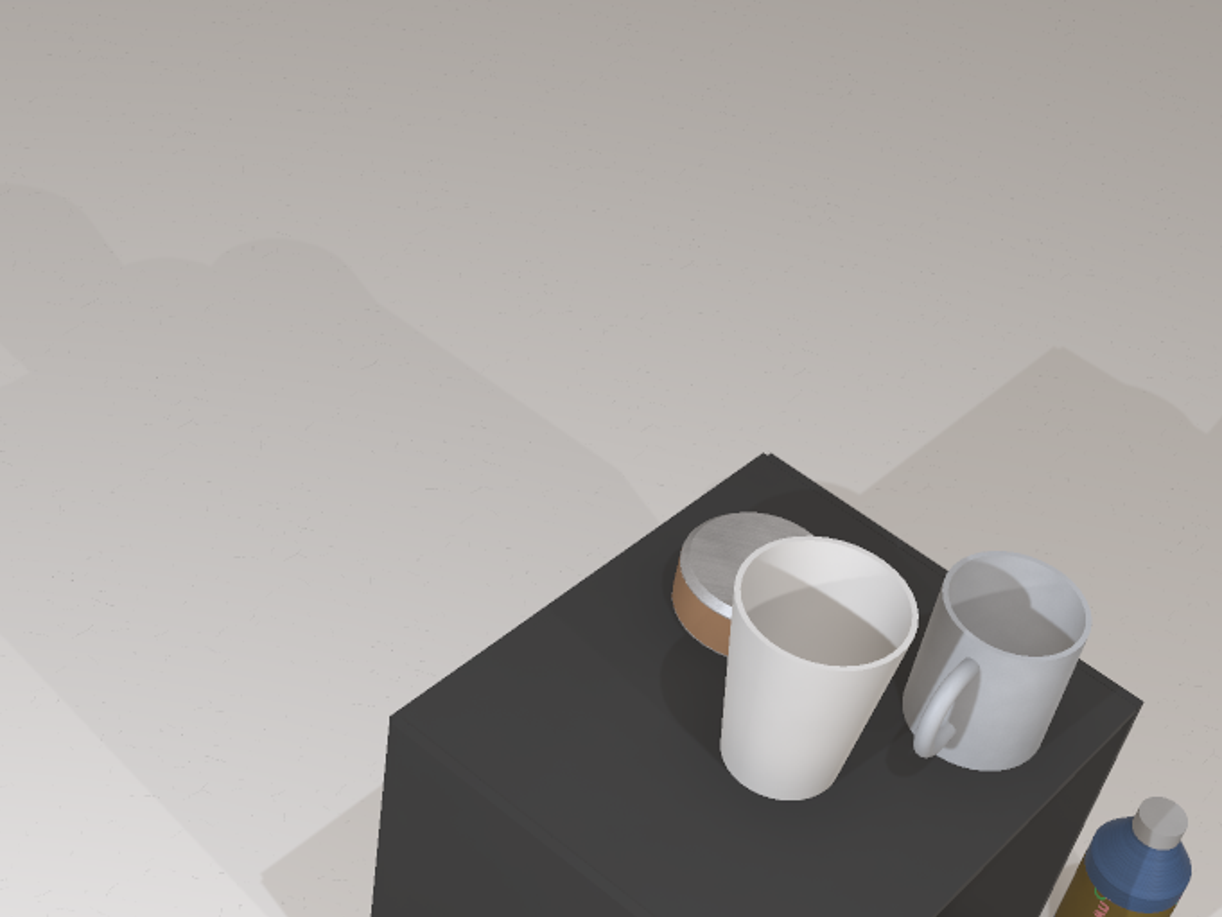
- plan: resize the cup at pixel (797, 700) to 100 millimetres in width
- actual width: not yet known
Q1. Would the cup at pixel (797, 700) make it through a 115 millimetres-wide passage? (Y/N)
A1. Y.

